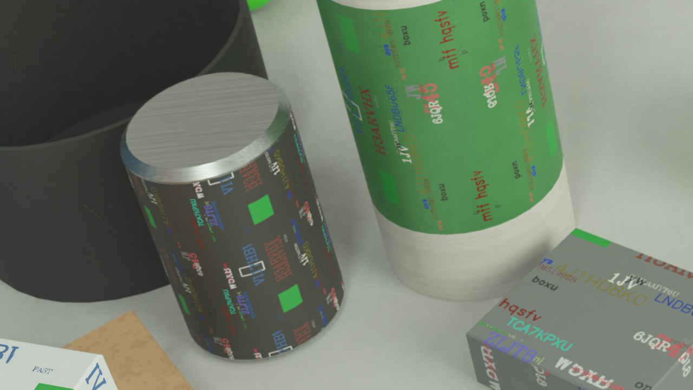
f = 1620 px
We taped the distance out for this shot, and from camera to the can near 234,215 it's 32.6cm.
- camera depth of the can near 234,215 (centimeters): 32.6
